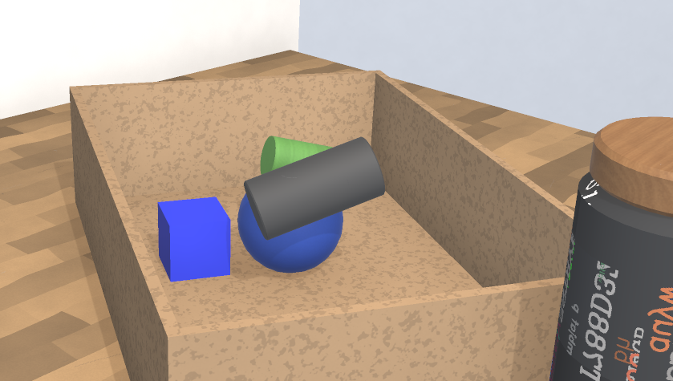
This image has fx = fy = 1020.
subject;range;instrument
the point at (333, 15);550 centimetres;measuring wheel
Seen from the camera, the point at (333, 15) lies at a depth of 550 centimetres.
